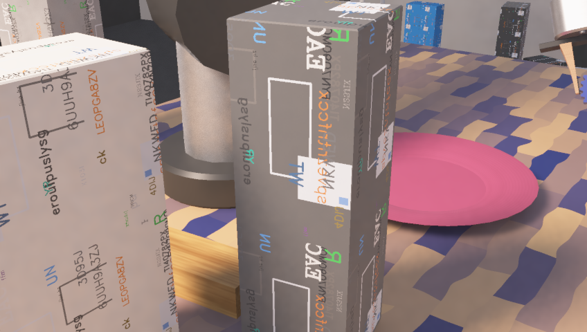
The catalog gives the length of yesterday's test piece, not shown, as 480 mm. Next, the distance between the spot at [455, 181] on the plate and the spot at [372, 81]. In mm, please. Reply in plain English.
Around 324 mm, point to point.

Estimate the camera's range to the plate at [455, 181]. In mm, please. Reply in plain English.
Somewhere near 585 mm.

